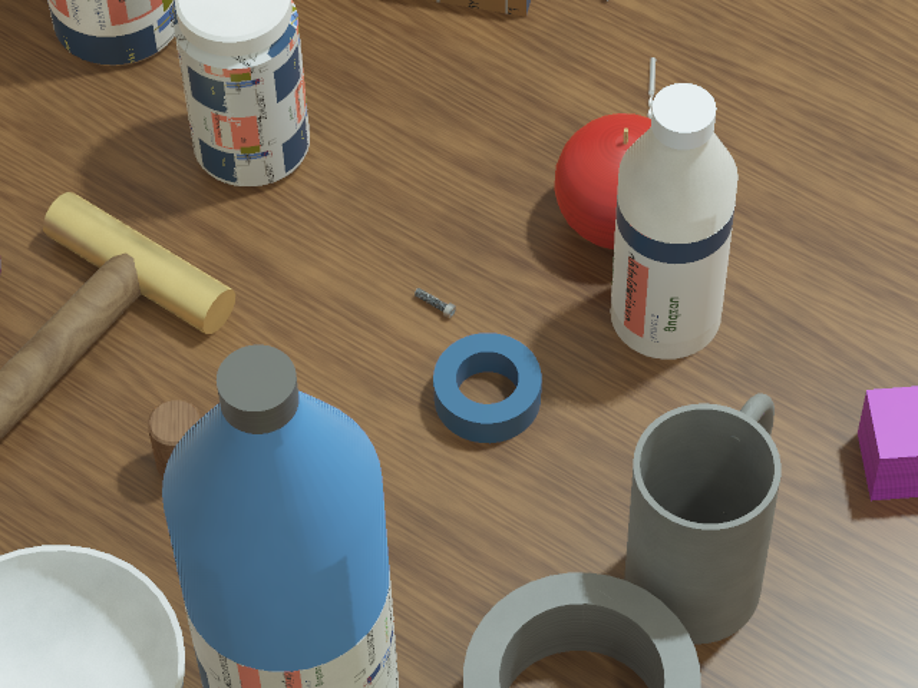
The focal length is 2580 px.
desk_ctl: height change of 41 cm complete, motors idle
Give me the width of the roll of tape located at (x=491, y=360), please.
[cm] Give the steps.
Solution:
Depth ≈ 130.8 cm
Edges: (433, 387), (540, 387)
Span in the image = 540 - 433 = 107 px
Physical span = depth × span in the image / focal length = 130.8 × 107 / 2580 = 5.4 cm
